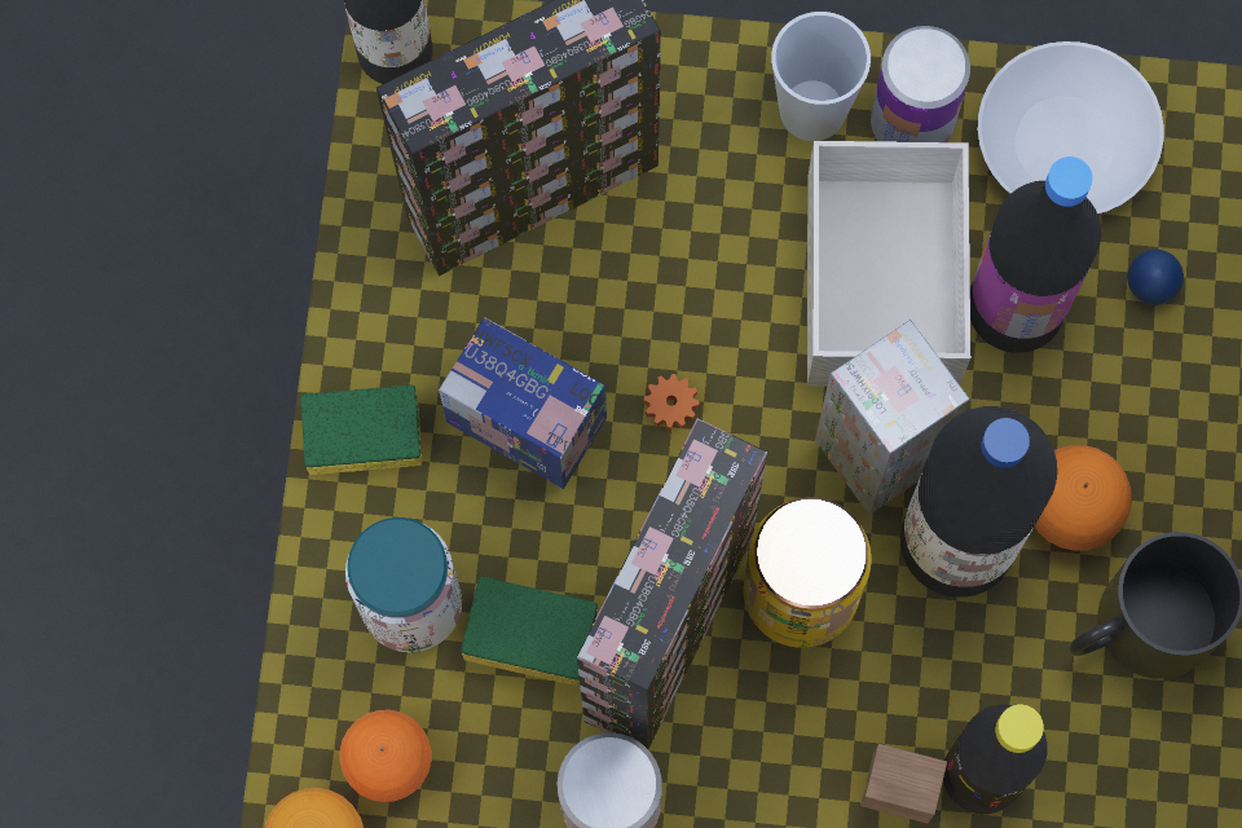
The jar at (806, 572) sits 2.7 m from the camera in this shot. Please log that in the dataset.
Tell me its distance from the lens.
According to the information above, 2.7 m.
